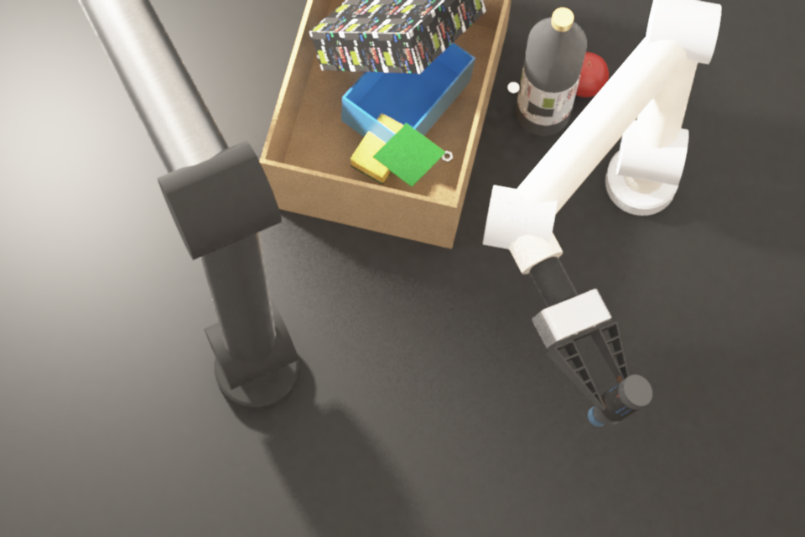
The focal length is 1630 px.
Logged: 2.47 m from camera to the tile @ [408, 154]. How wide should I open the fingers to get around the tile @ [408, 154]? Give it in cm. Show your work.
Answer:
Depth ≈ 247.0 cm (your figure)
Opposite edges: (391, 138), (426, 171)
Span in pixels = √((426 − 391)² + (171 − 138)²) = 48 px
Actual span = depth × span in pixels ÷ focal length = 247.0 × 48 ÷ 1630 = 7.3 cm
